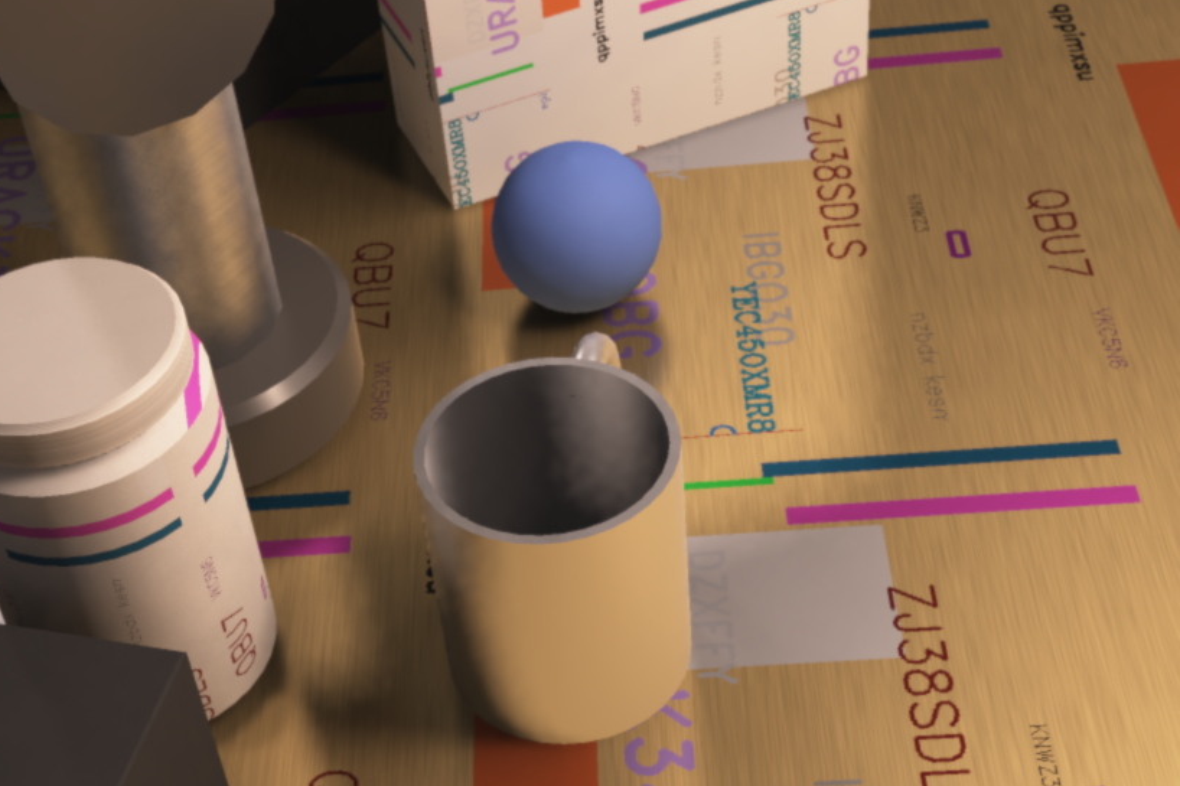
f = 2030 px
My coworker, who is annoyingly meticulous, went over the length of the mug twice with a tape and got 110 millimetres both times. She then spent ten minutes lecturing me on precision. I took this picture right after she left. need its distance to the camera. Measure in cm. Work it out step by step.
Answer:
Real span ~ 11.0 cm (from the question)
Edges: (530, 359), (598, 739)
Apparent span = sqrt((598 - 530)**2 + (739 - 359)**2) = 386 px
Depth = focal length * real span / apparent span = 2030 * 11.0 / 386 = 57.8 cm
